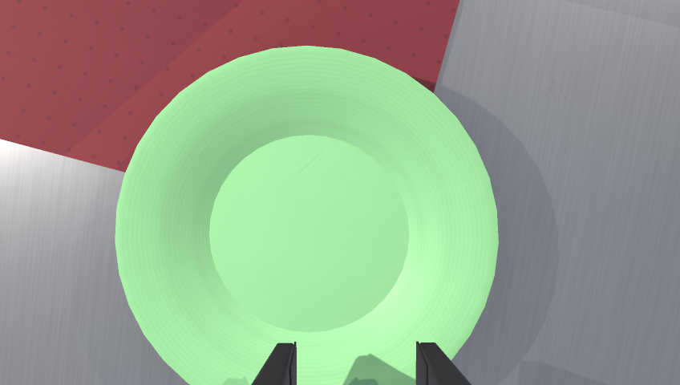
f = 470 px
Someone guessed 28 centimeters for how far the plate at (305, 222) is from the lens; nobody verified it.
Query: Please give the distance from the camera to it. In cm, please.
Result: roughly 19.8 cm
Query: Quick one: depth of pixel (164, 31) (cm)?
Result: roughly 19.5 cm
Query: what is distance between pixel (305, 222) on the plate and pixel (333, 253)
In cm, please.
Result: roughly 1.8 cm
